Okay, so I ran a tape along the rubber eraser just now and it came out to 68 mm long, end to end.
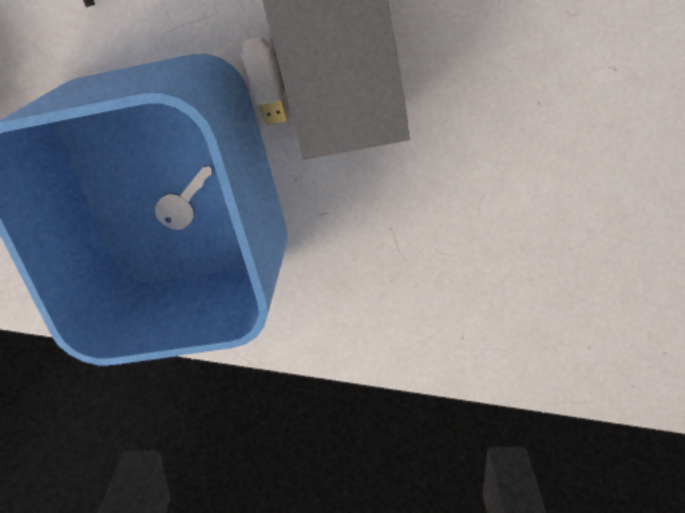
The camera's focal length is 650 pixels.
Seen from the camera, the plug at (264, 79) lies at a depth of 334 mm.
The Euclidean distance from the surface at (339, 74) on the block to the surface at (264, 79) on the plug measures 66 mm.
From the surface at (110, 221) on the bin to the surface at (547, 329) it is 279 mm.
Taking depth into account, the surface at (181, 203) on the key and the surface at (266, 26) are 113 mm apart.
